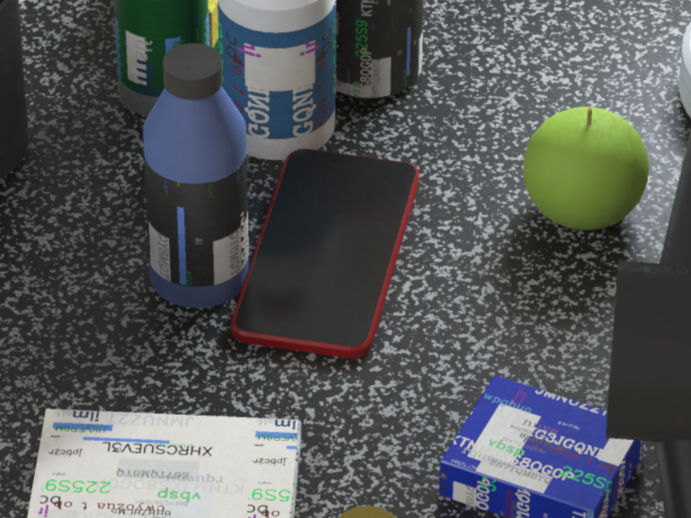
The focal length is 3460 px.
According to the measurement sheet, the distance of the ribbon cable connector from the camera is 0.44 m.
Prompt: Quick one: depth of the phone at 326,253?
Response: Approx. 1.85 m.

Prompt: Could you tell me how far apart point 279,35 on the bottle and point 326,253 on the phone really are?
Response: Approx. 0.12 m.

